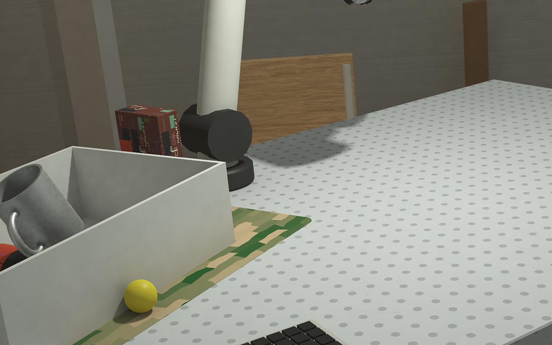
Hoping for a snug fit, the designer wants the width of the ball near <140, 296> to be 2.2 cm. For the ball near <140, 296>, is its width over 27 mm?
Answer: Yes
